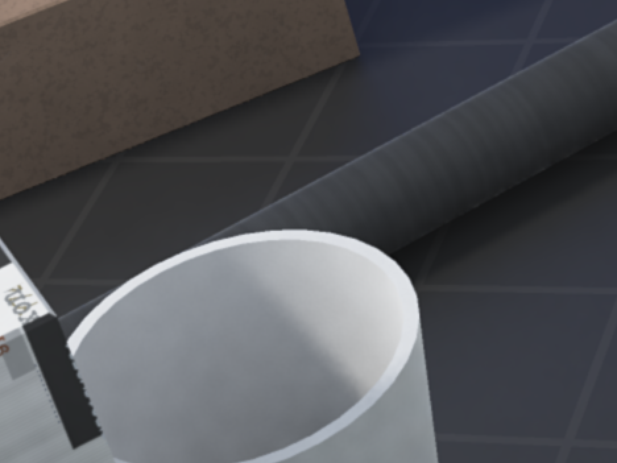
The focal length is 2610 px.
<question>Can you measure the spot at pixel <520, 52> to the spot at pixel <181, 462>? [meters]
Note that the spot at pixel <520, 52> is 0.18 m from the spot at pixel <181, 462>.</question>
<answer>0.18 m.</answer>
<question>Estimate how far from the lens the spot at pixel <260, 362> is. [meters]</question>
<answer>0.444 m.</answer>
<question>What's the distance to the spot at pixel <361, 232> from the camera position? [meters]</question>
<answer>0.526 m.</answer>
